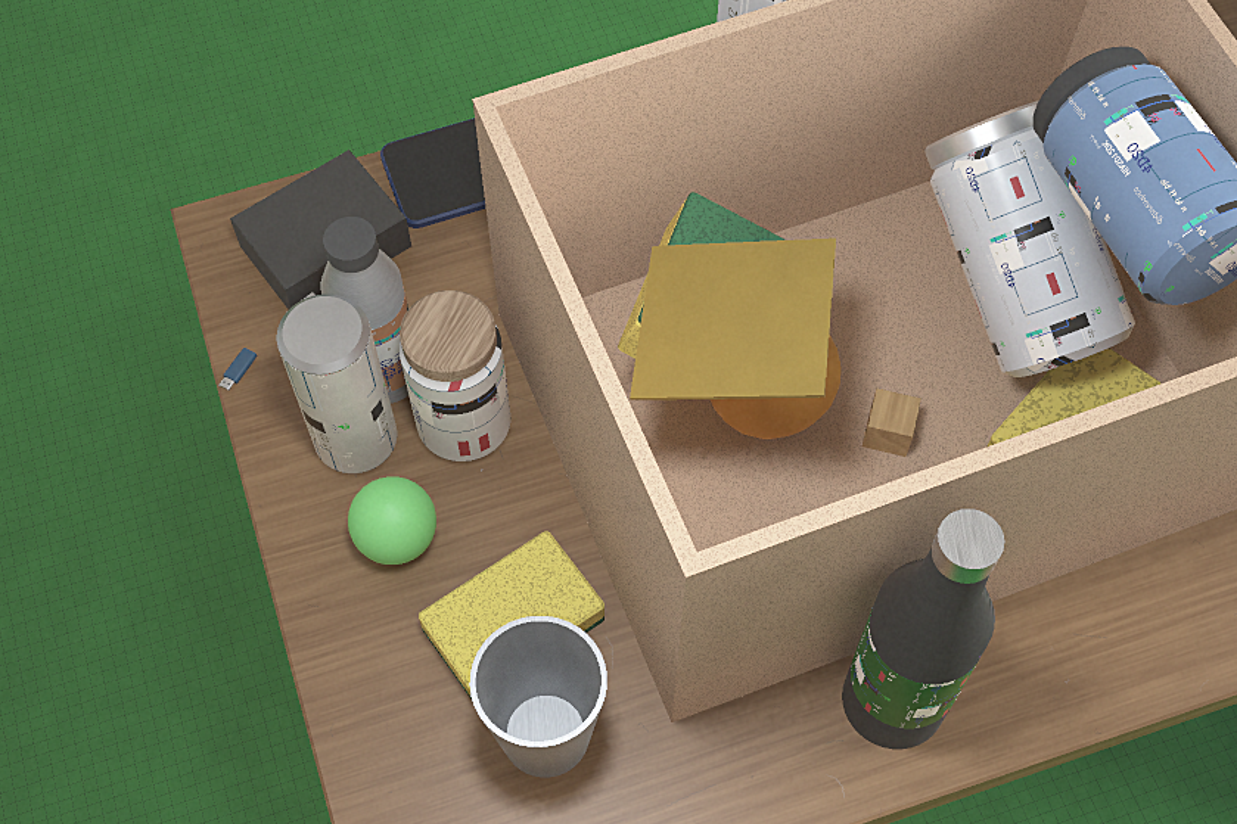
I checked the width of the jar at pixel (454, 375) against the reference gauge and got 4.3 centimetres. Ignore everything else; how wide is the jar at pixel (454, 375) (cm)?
4.3 centimetres
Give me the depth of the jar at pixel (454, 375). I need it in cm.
69.8 centimetres
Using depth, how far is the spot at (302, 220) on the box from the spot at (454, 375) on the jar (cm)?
16.1 centimetres
